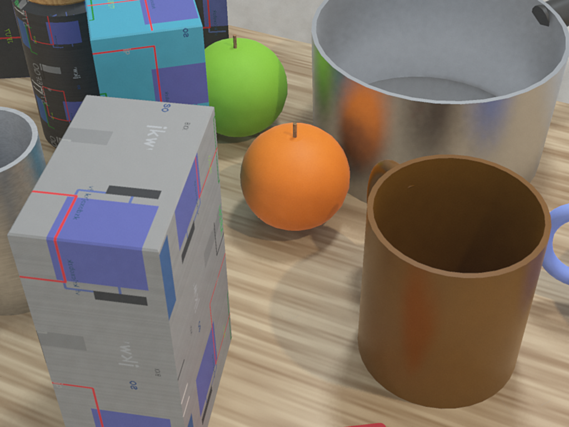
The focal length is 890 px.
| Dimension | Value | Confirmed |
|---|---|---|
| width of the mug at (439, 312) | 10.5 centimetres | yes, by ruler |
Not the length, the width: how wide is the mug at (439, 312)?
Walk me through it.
True size ≈ 10.5 cm, as given
Answer: 10.5 cm
